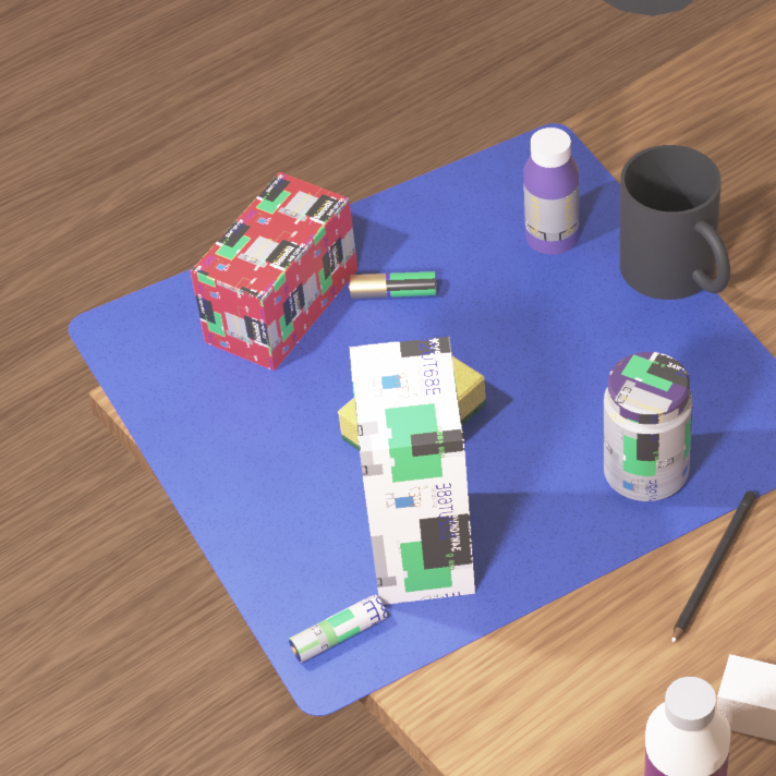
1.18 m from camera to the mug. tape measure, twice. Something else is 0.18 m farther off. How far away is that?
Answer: 1.36 m.
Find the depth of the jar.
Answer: 1.07 m.
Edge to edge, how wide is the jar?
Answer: 0.04 m.
